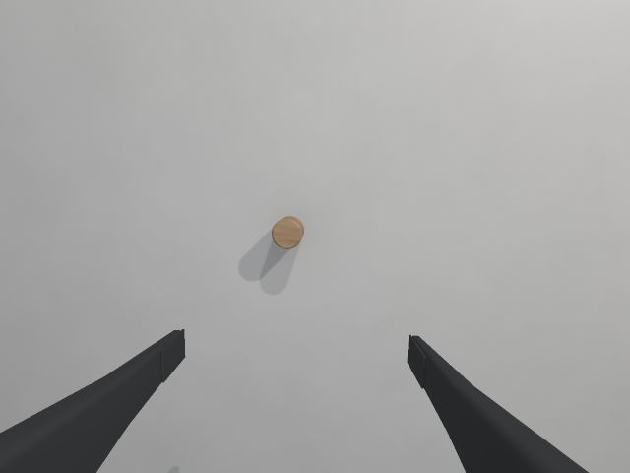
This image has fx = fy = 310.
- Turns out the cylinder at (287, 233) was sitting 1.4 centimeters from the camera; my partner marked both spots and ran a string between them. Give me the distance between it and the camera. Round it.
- It looks closer to 23 centimeters, so I'd double-check that 1.4 centimeters.
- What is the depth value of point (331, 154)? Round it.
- 25 centimeters.
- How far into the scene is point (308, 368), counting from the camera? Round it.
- 27 centimeters.
